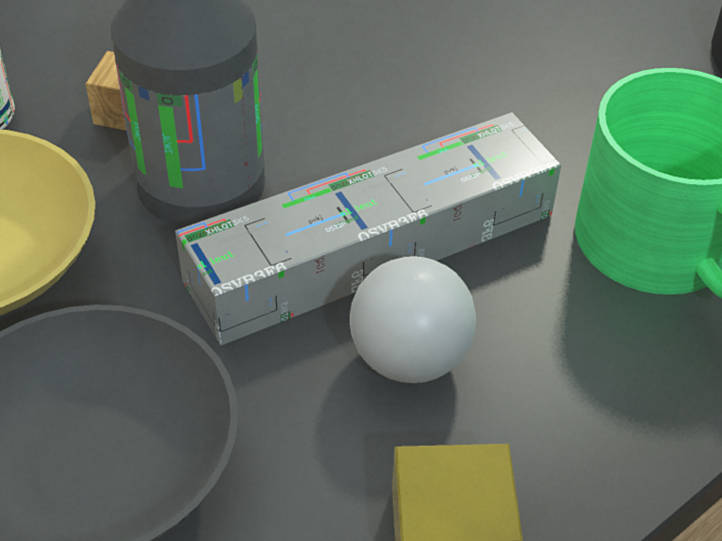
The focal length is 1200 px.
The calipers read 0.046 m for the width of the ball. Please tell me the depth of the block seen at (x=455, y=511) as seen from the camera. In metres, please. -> 0.392 m
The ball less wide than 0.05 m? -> yes
